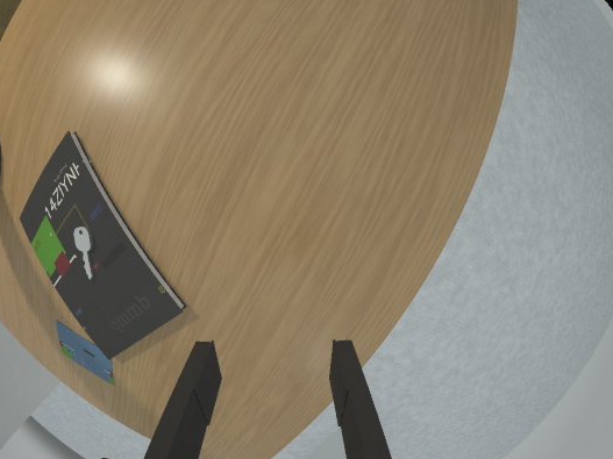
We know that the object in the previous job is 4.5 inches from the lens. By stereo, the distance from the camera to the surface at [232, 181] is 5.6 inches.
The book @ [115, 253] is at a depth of 5.4 inches.
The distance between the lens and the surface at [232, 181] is 5.6 inches.
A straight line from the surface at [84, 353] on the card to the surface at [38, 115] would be 9.4 inches long.
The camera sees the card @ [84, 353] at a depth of 6.4 inches.
